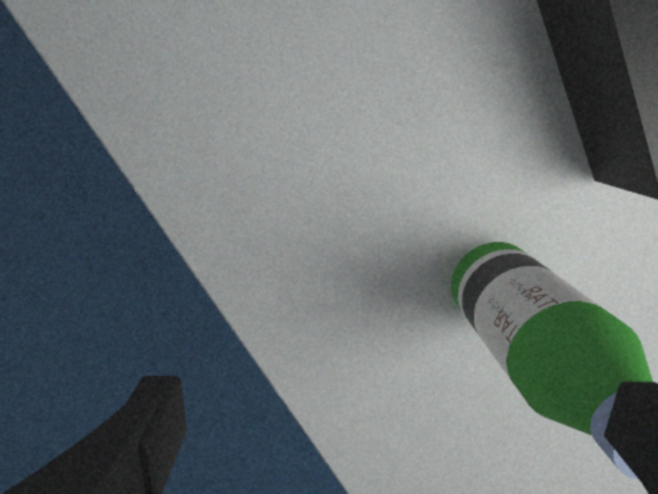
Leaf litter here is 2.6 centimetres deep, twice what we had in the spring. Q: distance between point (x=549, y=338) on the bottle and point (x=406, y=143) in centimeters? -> 13 centimetres
